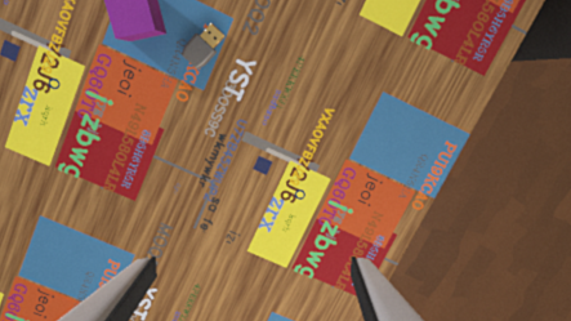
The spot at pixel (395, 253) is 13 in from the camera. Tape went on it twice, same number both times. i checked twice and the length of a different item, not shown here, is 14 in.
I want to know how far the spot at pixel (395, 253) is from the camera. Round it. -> 13 in.
